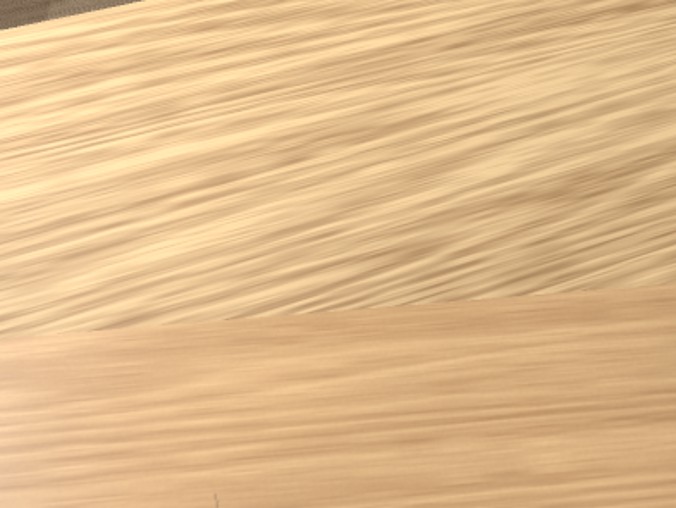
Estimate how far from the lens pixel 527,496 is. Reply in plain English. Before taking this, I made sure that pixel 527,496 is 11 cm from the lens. 11 cm from the camera.
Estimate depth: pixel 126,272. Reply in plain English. 13.9 cm from the camera.
